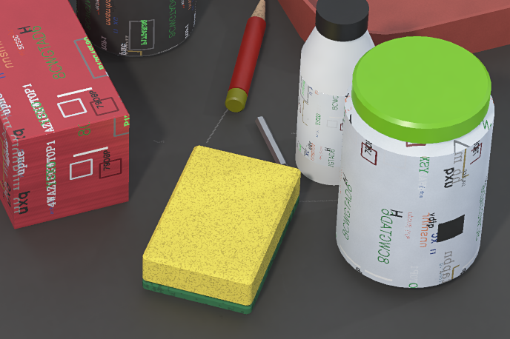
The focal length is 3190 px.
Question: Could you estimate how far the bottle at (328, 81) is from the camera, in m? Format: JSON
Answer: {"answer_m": 1.82}

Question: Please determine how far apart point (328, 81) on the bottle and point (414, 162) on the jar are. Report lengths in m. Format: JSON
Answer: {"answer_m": 0.1}

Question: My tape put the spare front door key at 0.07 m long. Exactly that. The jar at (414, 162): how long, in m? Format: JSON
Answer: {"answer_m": 0.14}

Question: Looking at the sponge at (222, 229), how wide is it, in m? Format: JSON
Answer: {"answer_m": 0.07}

